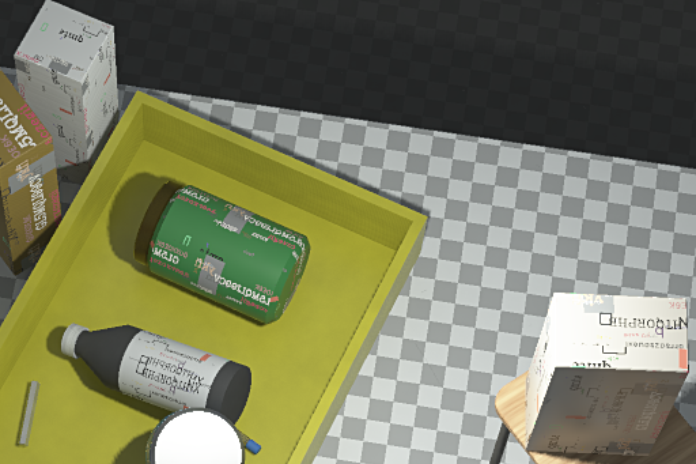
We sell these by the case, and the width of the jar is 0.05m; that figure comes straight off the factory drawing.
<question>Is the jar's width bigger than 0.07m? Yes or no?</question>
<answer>no</answer>
